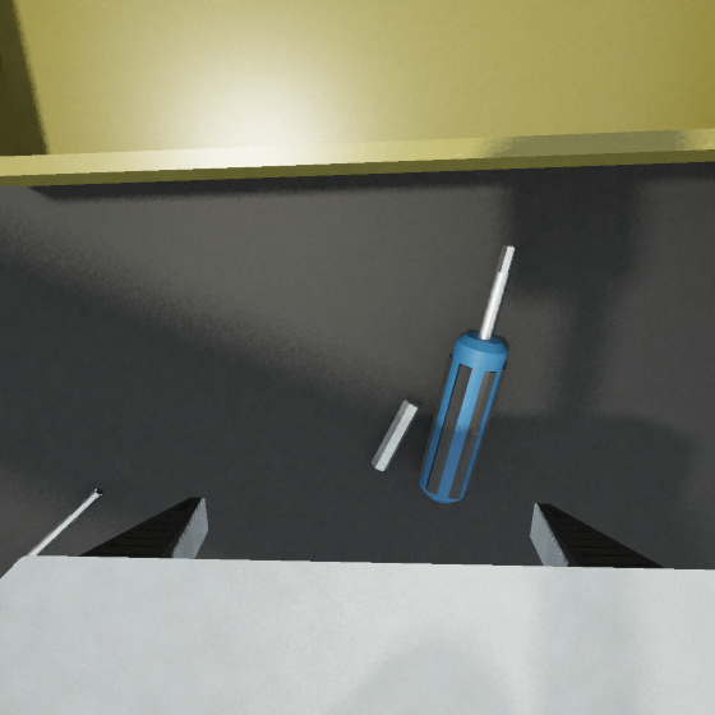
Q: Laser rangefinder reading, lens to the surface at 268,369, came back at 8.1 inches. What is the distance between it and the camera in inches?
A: 8.1 inches
